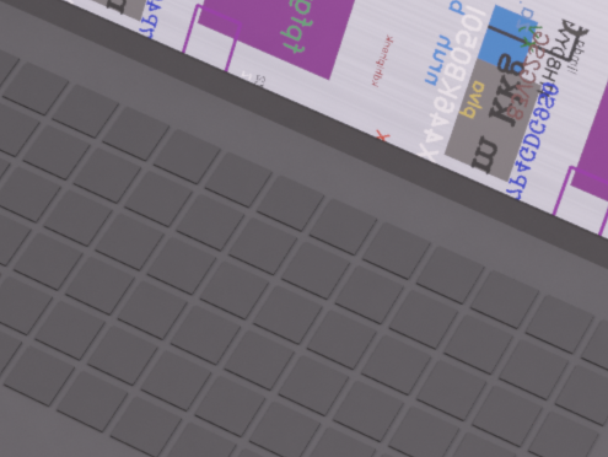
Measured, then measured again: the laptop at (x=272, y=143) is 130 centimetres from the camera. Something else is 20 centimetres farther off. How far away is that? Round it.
150 centimetres
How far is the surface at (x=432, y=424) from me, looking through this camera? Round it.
about 123 centimetres
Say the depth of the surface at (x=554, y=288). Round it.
about 127 centimetres
